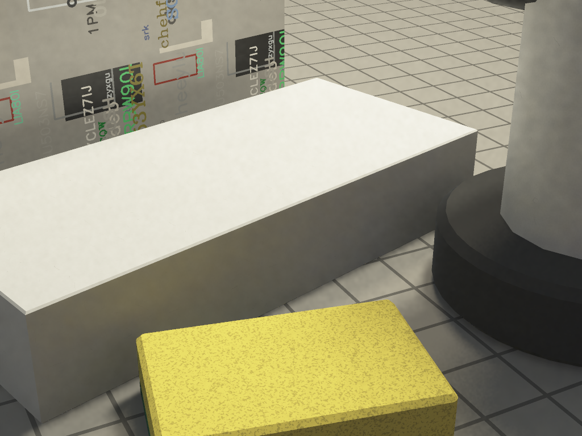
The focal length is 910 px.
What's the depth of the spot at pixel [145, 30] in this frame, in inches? About 19 in.
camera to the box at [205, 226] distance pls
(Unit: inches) About 14.3 in.
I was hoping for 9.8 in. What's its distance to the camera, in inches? About 14.3 in.
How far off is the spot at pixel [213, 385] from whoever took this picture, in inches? About 12.1 in.
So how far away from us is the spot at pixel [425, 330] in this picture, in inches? About 15.1 in.
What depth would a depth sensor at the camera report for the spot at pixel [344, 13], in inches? About 34.2 in.
